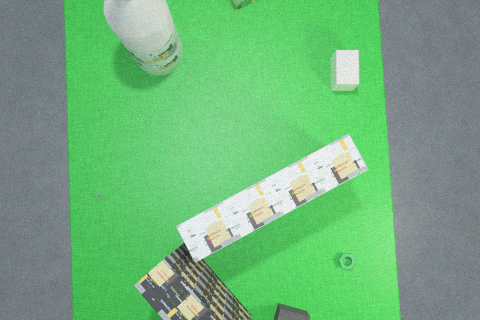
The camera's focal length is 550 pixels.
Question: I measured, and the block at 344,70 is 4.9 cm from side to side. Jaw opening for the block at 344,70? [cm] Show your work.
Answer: Physical size = 4.9 cm (given)
There's nothing to calculate: the width is 4.9 cm.
